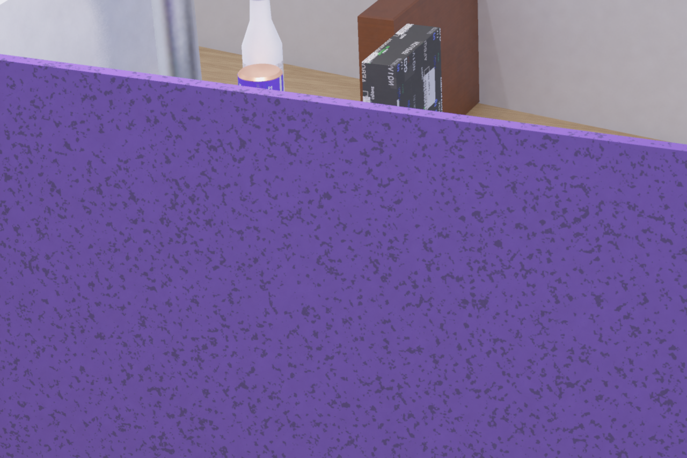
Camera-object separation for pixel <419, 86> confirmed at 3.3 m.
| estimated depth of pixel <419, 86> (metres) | 3.3 |
